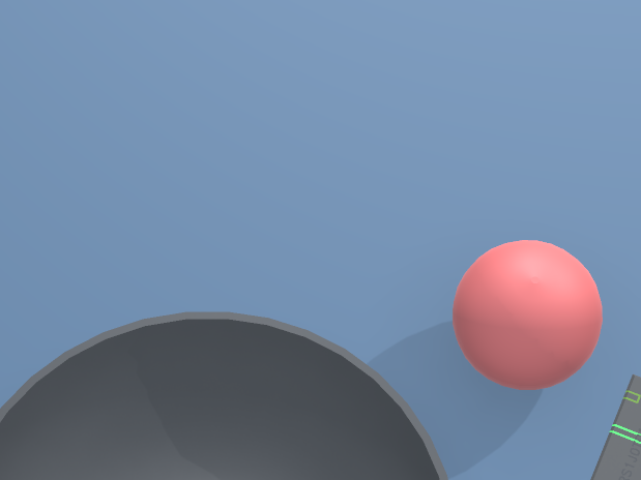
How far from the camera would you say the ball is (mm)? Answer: 831
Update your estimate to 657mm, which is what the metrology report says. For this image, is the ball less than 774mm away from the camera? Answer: Yes.
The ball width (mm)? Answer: 44
